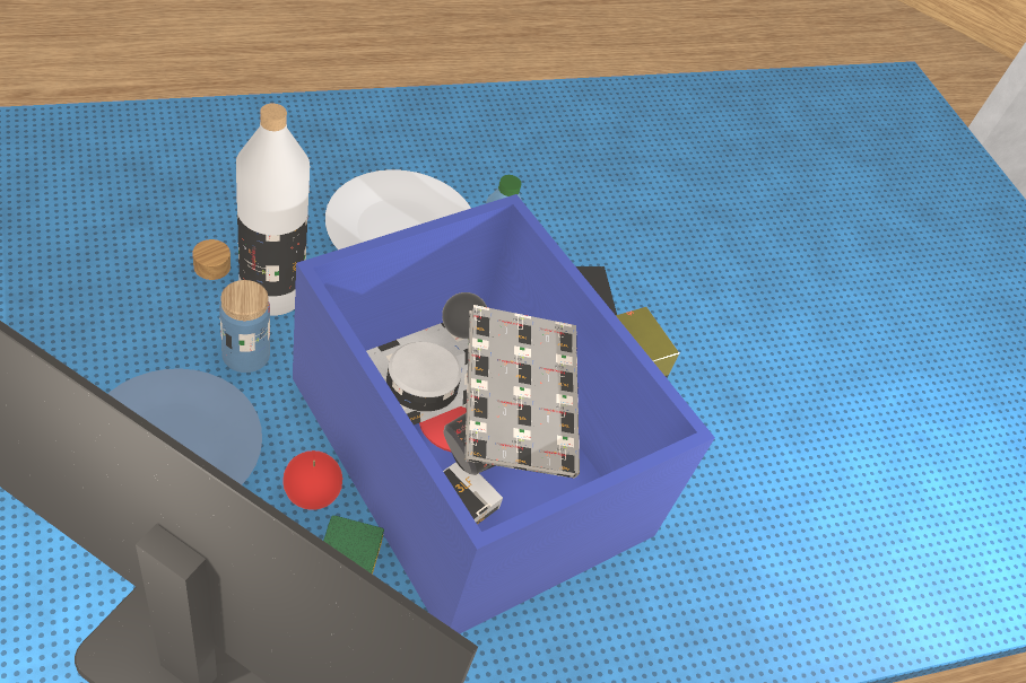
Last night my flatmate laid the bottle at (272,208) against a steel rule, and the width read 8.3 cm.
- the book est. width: 12.6 cm.
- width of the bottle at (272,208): 8.3 cm.
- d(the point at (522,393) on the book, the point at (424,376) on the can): 11.6 cm.
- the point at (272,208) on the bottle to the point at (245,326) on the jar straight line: 14.4 cm.
